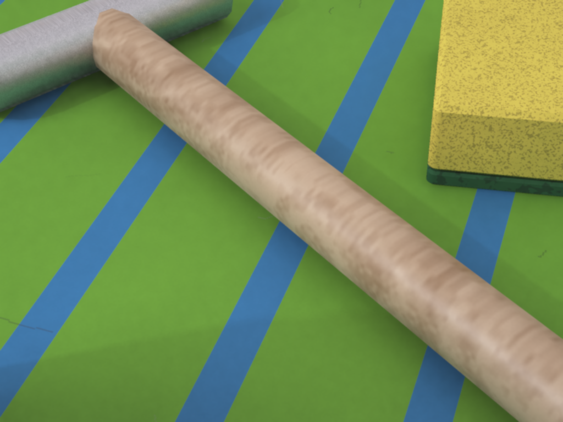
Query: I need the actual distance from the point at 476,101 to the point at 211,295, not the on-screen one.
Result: 10.7 centimetres
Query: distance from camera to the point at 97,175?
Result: 35.5 centimetres
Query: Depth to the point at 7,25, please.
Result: 43.1 centimetres
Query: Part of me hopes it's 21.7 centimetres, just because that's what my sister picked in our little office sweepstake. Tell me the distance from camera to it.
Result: 43.1 centimetres
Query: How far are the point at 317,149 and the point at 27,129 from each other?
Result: 11 centimetres
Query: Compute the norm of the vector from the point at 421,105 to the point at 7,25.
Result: 18.3 centimetres
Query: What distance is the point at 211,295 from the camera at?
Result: 31 centimetres
